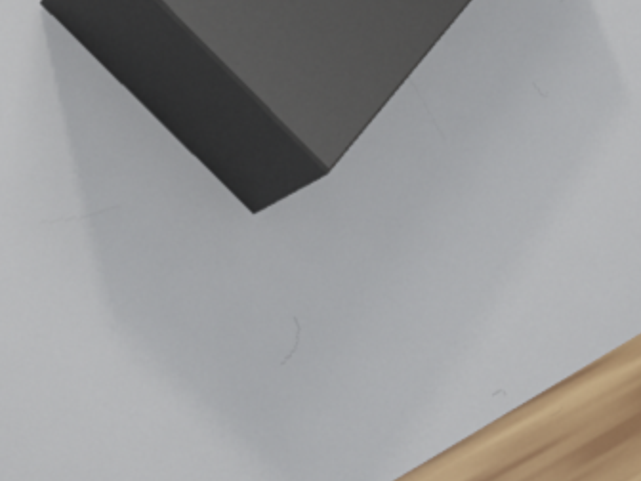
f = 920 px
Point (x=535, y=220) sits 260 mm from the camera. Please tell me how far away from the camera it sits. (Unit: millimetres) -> I'll go with the given 260 mm.
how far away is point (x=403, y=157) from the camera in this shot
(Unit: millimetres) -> Depth: 244 mm.
